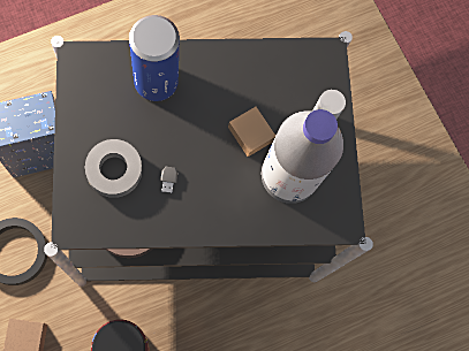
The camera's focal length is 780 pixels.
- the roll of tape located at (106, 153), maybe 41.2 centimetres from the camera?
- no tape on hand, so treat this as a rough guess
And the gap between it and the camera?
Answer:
About 88.9 centimetres
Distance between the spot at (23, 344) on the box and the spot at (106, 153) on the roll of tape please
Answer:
About 39.2 centimetres
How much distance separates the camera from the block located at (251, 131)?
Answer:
About 89.6 centimetres
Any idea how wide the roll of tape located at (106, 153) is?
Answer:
About 6.3 centimetres
